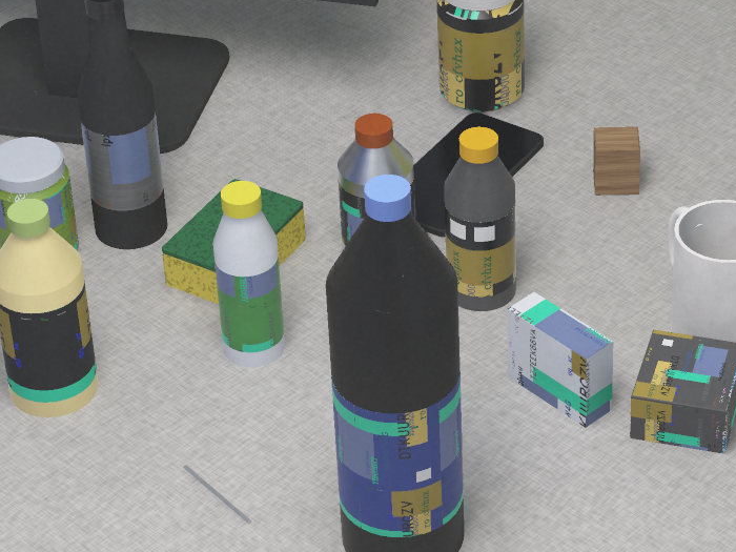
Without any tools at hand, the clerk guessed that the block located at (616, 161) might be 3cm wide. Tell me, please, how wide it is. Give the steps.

Distance from the camera ≈ 221.2 cm
Edge pixels: (593, 161), (639, 161)
Size in the image = 639 - 593 = 46 px
Focal length ≈ 2680 px
Physical size = distance from the camera × size in the image / focal length = 221.2 × 46 / 2680 = 3.8 cm
